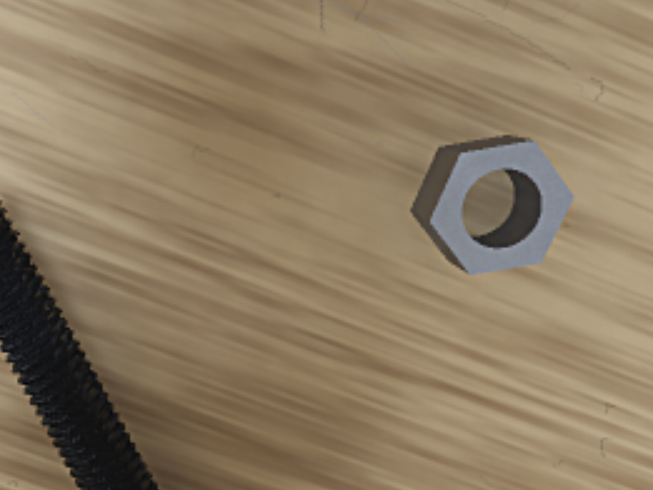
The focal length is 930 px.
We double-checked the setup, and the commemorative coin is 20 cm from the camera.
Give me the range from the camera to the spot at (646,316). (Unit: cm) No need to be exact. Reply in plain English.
The z-distance from the camera to the spot at (646,316) is 23 cm.

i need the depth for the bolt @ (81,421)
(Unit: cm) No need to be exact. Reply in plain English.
Along the camera's viewing axis, the bolt @ (81,421) is 19 cm out.

